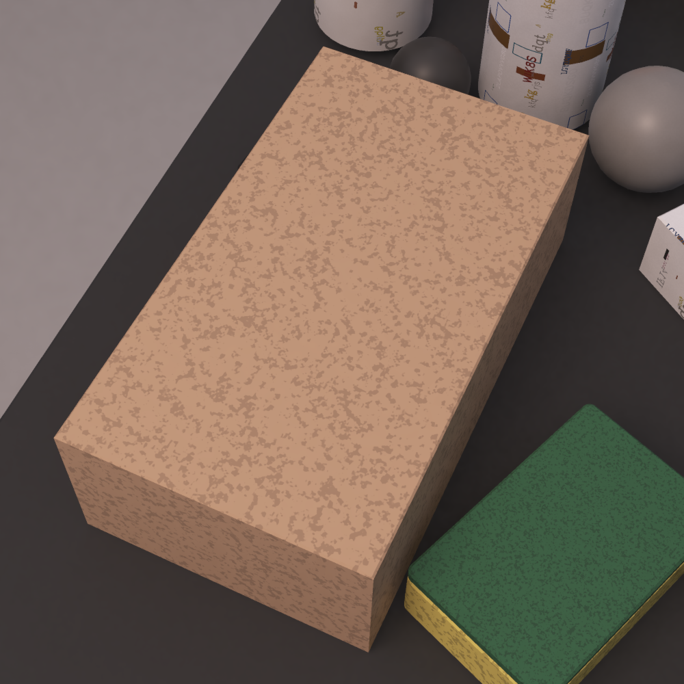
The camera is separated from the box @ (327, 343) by 43.6 cm.
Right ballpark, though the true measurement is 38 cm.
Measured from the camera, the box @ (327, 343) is 38 cm away.
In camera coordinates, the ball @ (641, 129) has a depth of 45.8 cm.
